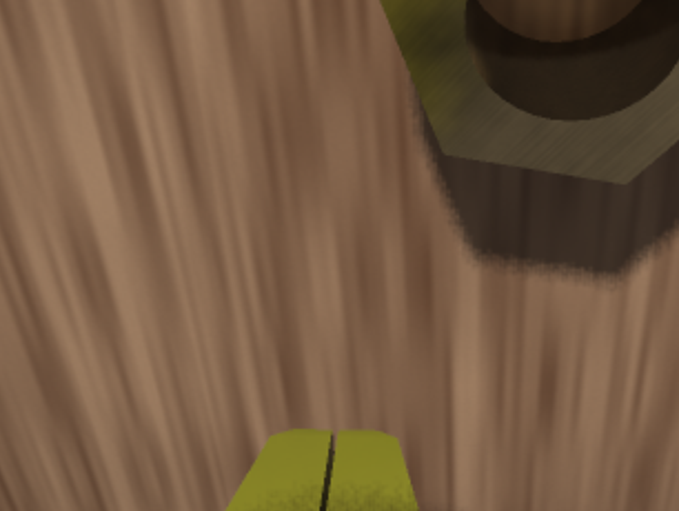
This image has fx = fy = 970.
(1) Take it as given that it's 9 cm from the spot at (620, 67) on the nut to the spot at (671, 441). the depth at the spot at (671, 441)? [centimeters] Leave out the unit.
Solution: 18
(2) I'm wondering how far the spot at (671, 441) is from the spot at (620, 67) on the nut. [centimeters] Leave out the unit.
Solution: 9
